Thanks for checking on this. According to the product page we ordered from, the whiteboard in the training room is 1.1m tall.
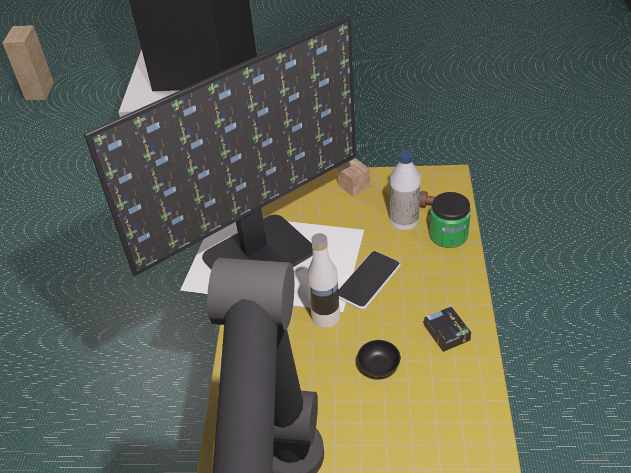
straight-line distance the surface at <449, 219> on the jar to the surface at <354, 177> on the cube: 0.28m.
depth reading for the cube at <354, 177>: 1.82m.
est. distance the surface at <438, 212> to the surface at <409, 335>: 0.29m.
